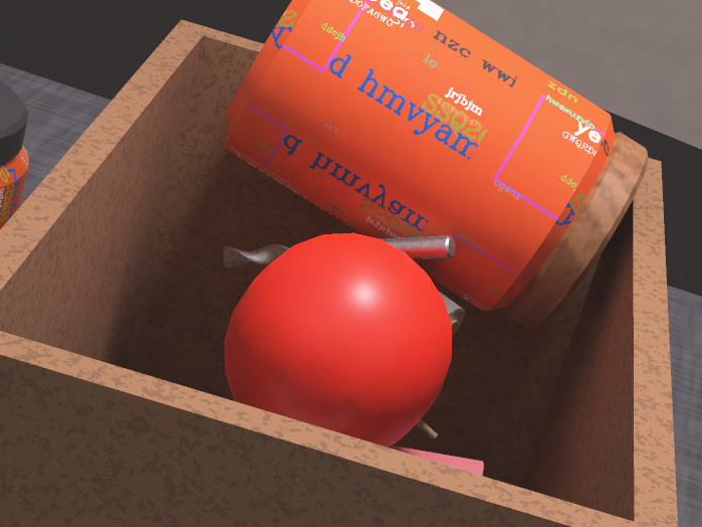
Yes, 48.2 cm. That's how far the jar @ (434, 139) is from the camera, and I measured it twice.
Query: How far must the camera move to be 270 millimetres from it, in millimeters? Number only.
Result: 212
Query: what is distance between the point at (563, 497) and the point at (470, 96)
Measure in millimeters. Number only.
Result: 108
